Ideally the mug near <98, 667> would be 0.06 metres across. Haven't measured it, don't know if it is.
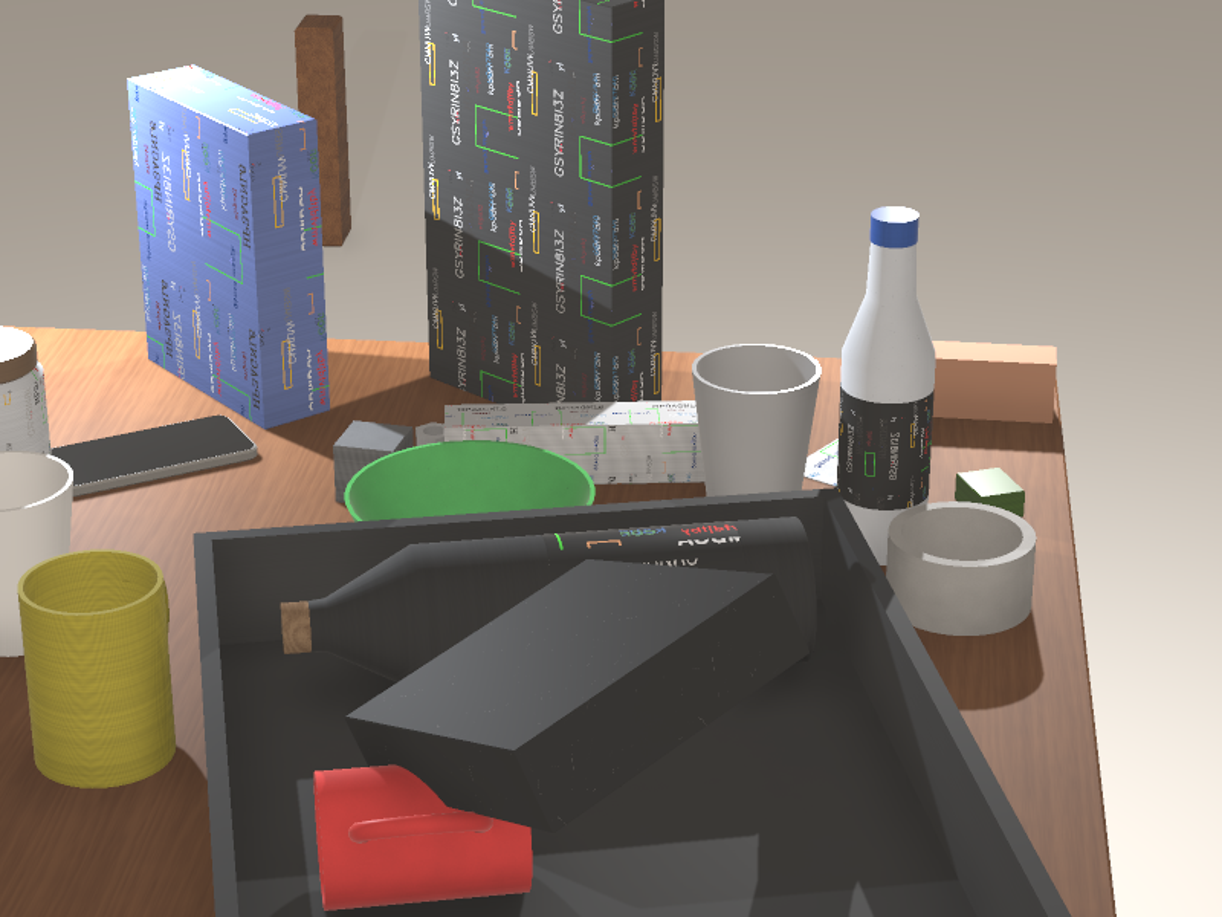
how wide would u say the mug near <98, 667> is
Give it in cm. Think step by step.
Distance from the camera ≈ 156.4 cm
Endpoints: (26, 675), (169, 661)
Span in the image = √((169 − 26)² + (675 − 661)²) = 144 px
Focal length ≈ 2800 px
Real span = distance from the camera × span in the image / focal length = 156.4 × 144 / 2800 = 8.0 cm
